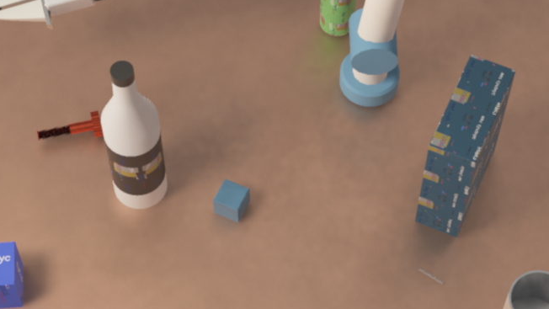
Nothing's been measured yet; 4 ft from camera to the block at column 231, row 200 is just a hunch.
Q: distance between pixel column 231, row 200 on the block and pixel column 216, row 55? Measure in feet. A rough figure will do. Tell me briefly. roughly 1 ft
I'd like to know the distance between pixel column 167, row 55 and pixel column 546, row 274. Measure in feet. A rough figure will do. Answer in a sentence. It comes to 2 ft.
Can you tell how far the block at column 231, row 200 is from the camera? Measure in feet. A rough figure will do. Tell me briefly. Approximately 7 ft.
